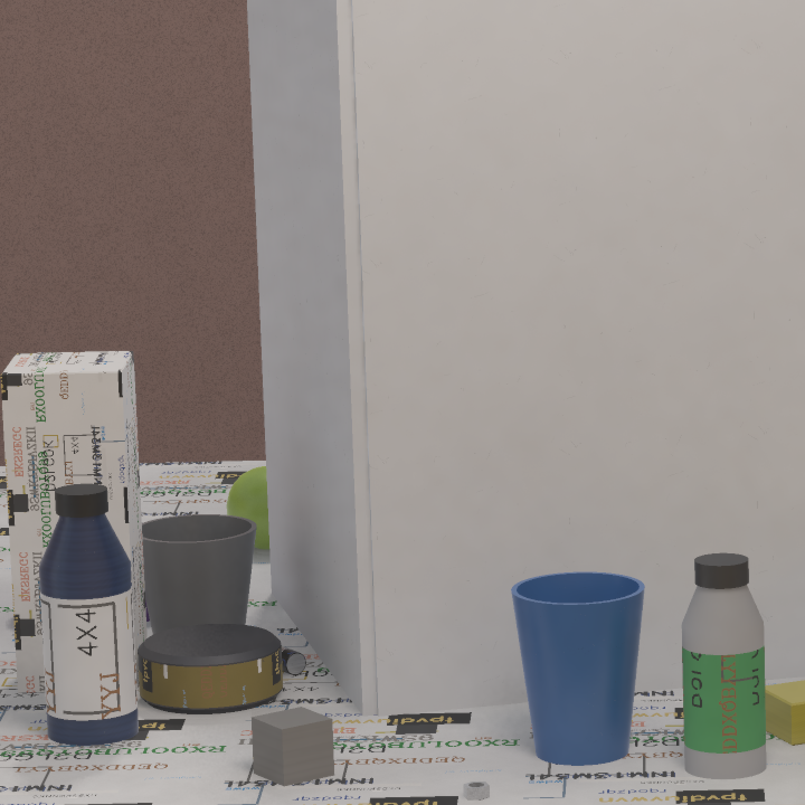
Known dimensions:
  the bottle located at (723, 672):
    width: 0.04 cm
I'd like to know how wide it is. About 0.04 m, going by the photo. Is 0.04 cm a typo?
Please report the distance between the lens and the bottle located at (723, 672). It's about 2.35 m away.
